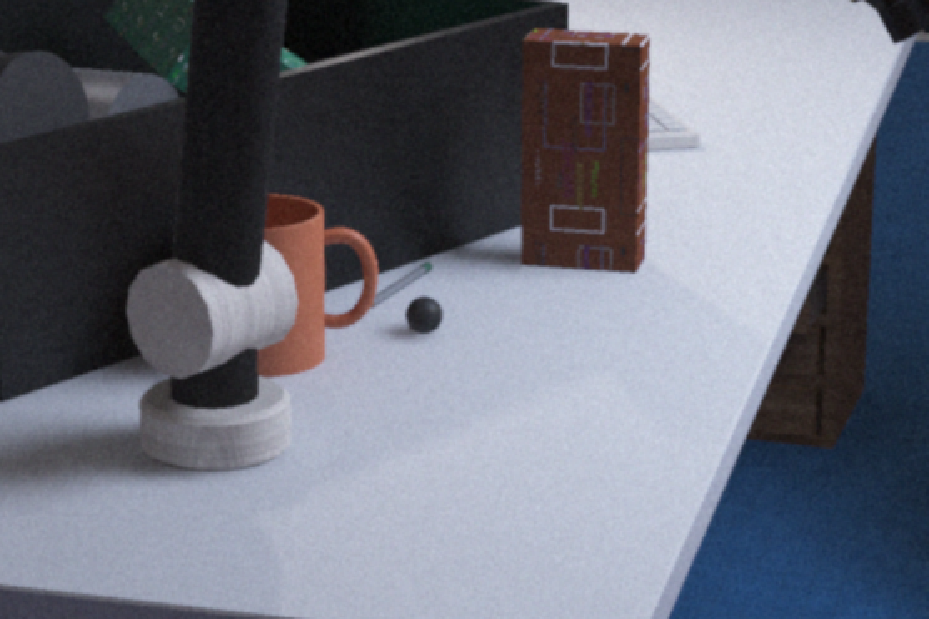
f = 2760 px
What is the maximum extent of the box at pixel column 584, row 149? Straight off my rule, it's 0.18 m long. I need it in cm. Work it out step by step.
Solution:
Real size = 18.0 cm (your figure)
So the length is 18.0 cm.
